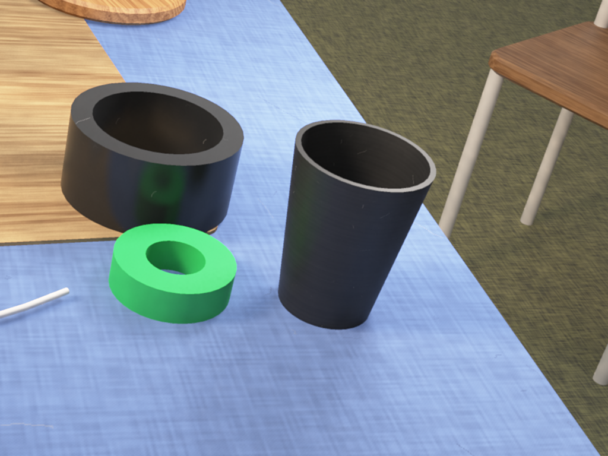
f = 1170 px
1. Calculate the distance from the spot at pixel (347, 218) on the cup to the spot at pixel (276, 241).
I get 11.6 centimetres.
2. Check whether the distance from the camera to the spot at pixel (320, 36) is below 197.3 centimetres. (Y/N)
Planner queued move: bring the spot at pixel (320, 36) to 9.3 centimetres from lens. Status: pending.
N.
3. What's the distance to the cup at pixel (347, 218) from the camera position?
The depth is 57.8 centimetres.
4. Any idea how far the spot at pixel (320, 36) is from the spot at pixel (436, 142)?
It comes to 58.9 centimetres.
